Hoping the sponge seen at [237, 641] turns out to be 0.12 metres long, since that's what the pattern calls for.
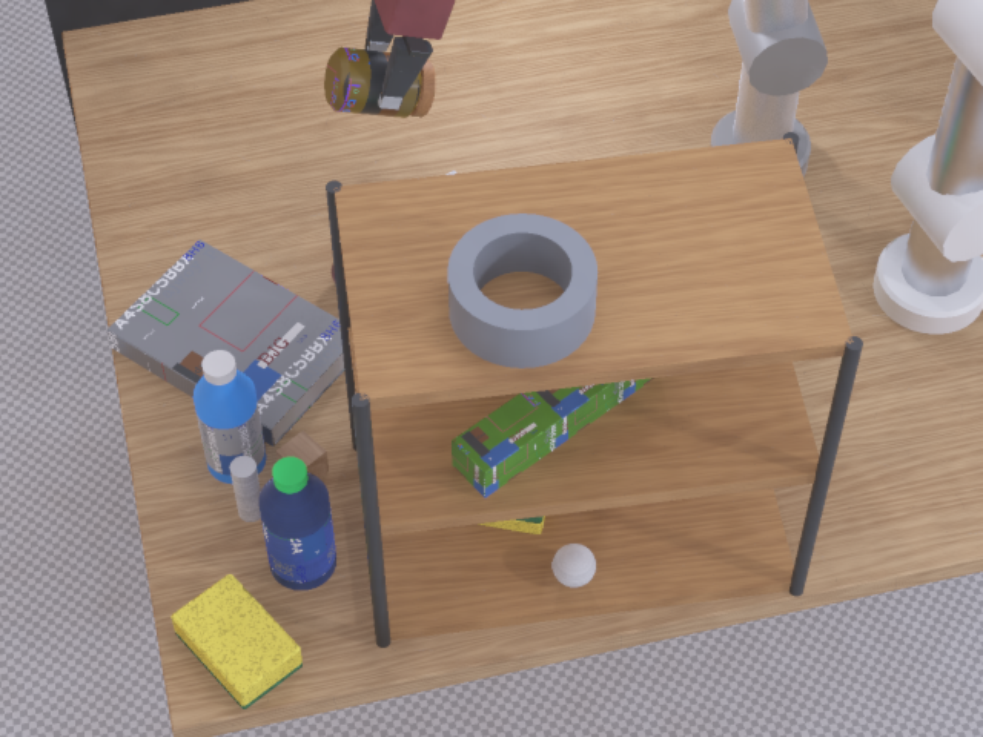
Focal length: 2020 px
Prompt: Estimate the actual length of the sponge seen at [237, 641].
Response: around 0.11 metres

